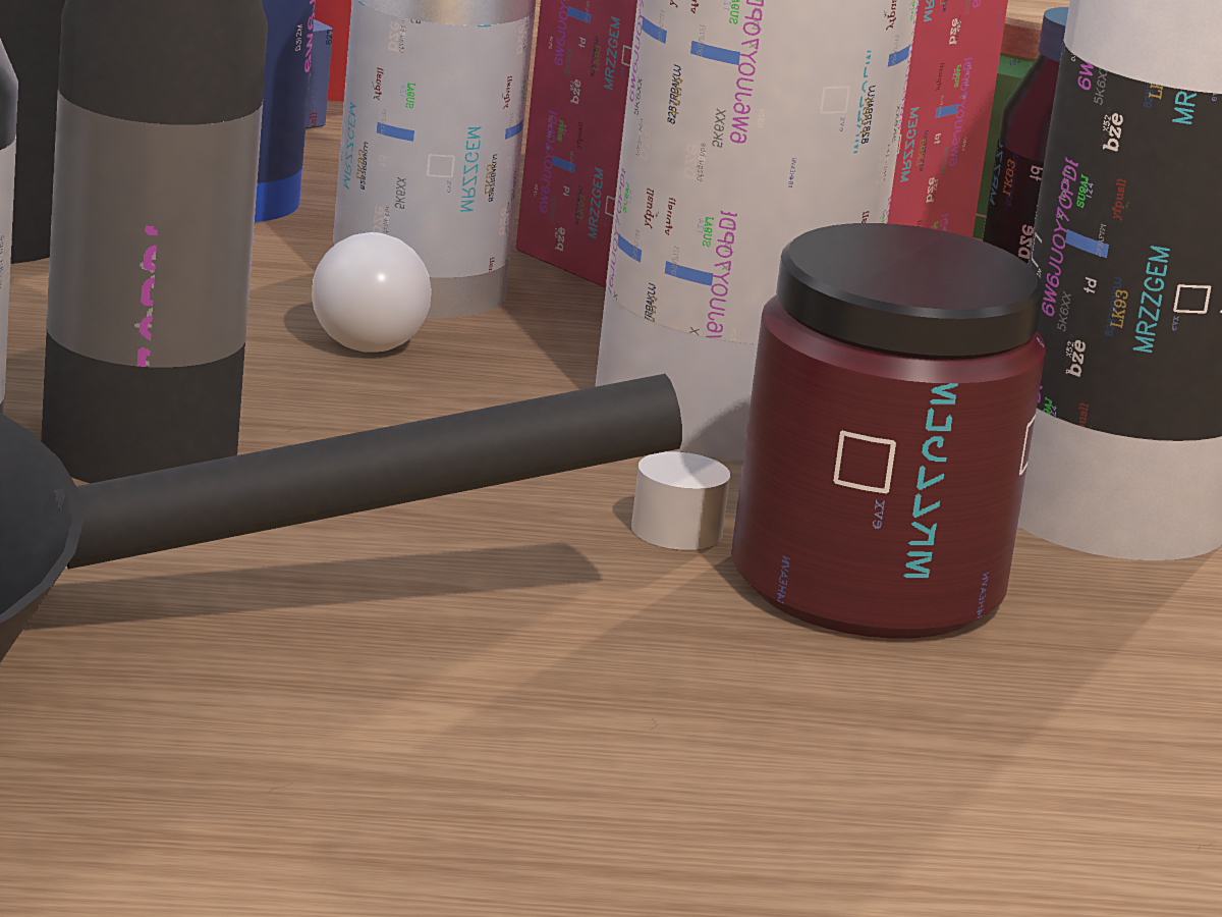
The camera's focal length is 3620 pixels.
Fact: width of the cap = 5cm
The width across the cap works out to 5cm.
